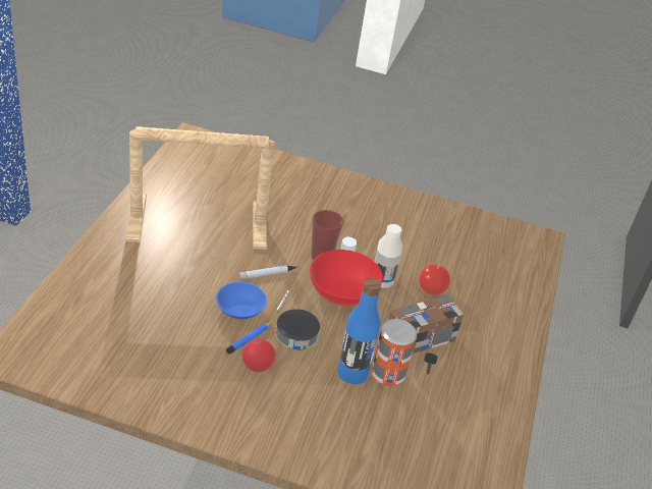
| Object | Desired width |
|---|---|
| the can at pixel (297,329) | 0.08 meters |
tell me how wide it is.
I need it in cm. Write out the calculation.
Distance ≈ 173.4 cm
Opposite edges: (276, 329), (319, 329)
Apparent span = 319 − 276 = 43 px
Focal length ≈ 900 px
True span = distance × apparent span / focal length = 173.4 × 43 / 900 = 8.3 cm
